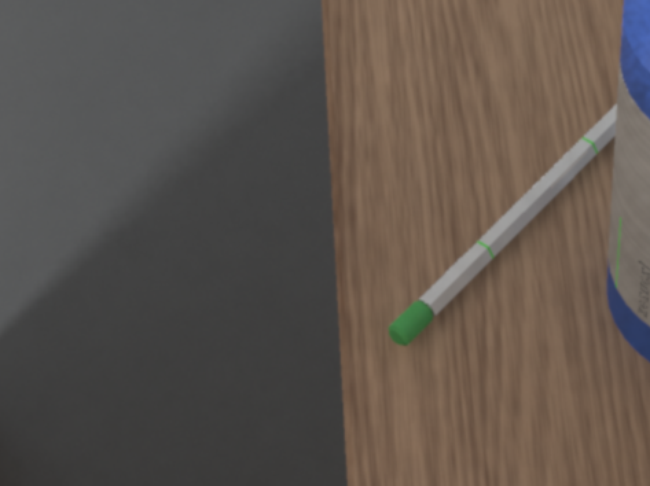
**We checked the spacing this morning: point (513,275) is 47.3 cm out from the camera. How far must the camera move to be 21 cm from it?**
26.3 cm

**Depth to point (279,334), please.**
Roughly 124.6 cm

